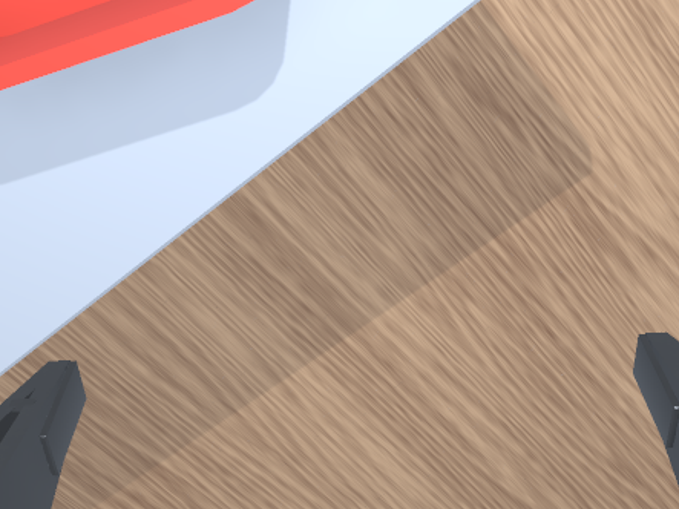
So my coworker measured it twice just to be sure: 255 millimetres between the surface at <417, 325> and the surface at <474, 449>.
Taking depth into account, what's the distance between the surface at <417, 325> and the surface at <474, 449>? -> 255 millimetres
